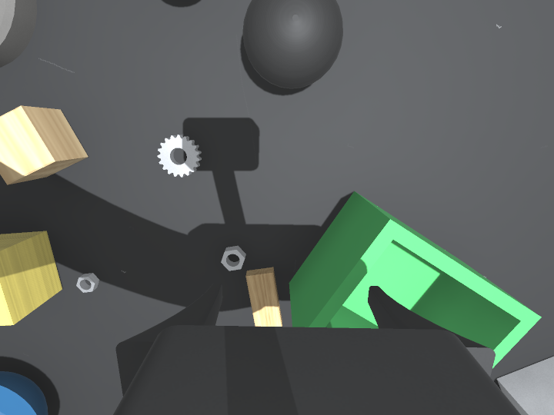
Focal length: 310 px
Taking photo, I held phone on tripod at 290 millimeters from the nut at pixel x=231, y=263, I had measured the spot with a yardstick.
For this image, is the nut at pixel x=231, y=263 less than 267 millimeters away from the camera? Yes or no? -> No
